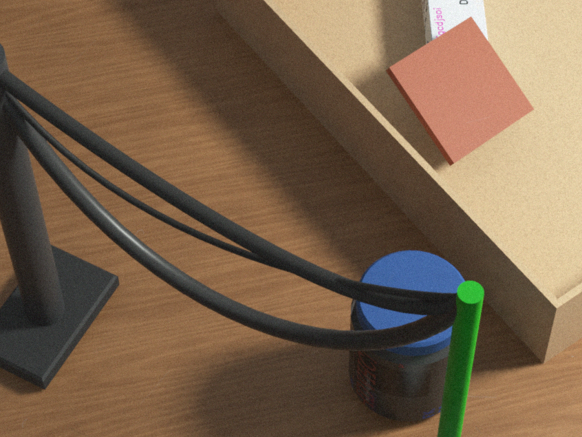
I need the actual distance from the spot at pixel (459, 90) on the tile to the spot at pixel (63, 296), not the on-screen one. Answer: Straight line: 324 mm.
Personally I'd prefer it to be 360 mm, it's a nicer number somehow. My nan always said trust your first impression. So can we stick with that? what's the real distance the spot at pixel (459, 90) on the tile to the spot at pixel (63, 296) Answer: Approximately 324 mm.
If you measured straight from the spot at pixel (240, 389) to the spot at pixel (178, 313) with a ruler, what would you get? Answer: 76 mm
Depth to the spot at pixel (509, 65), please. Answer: The camera is 1315 mm from the spot at pixel (509, 65).
